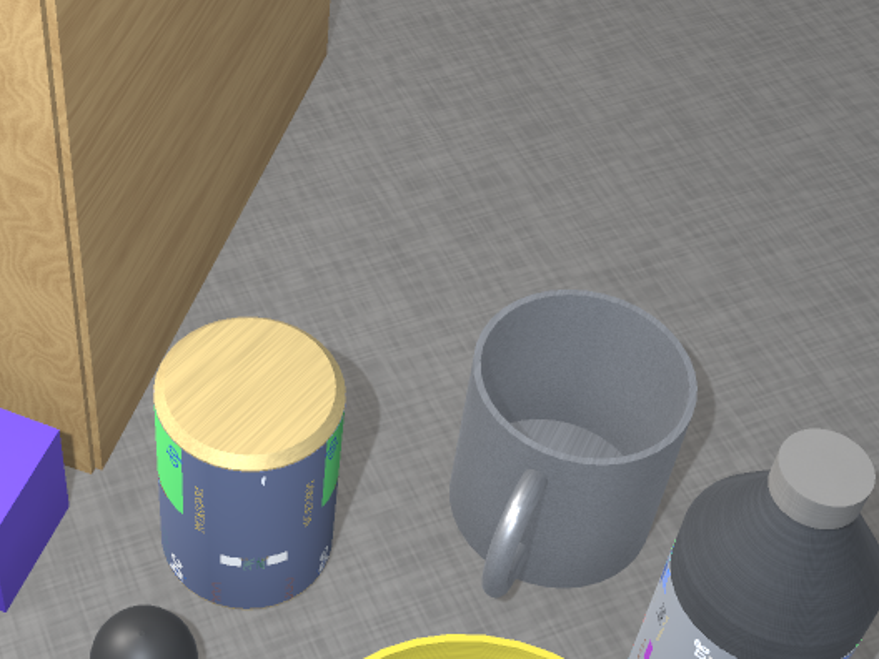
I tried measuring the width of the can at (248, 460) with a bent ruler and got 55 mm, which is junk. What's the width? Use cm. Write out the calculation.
Depth ≈ 61.0 cm
Endpoints: (157, 462), (338, 462)
Apparent size = 338 − 157 = 181 px
Focal length ≈ 1580 px
True size = depth × apparent size ÷ focal length = 61.0 × 181 ÷ 1580 = 7.0 cm
